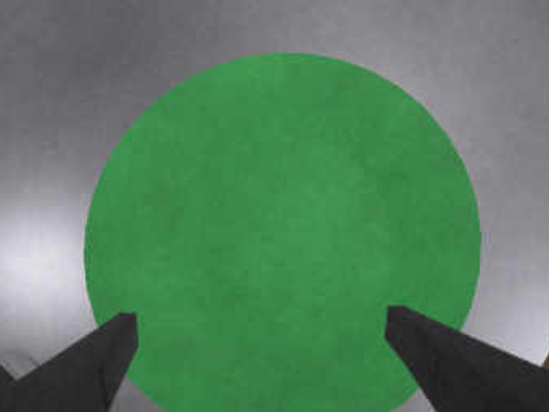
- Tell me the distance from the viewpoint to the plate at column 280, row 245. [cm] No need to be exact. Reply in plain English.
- Around 27 cm.
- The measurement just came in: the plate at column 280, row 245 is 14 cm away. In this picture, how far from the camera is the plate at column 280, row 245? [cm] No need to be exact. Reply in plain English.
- It's 14 cm away.
